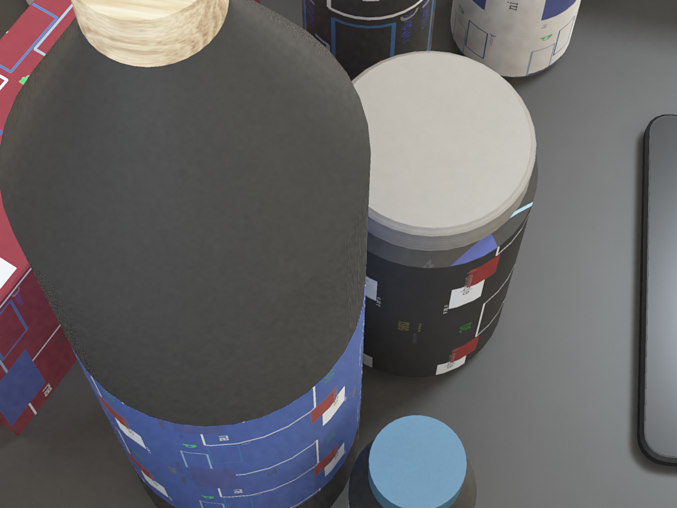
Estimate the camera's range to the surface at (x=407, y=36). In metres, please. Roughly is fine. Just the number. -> 0.54
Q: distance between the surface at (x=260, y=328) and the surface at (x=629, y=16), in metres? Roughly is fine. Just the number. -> 0.35
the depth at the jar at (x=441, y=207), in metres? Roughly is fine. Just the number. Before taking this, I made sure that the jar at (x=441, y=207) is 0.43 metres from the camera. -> 0.43
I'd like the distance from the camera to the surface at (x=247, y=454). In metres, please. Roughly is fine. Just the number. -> 0.41
